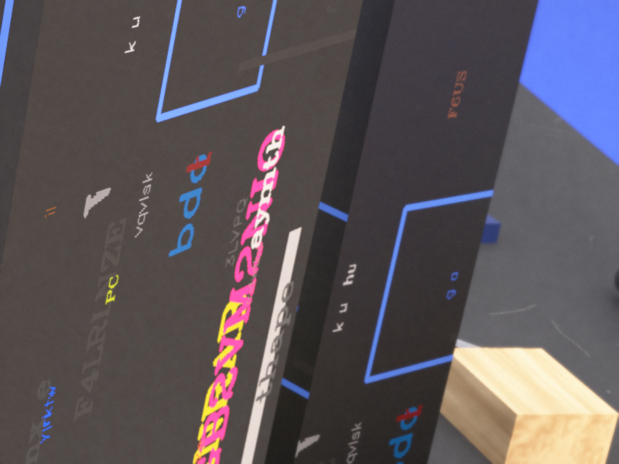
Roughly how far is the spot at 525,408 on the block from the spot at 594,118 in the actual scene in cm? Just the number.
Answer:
307.7
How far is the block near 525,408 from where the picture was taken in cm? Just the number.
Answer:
70.2
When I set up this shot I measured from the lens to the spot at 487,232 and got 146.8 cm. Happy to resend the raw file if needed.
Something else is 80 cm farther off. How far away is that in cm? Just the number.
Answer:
226.8
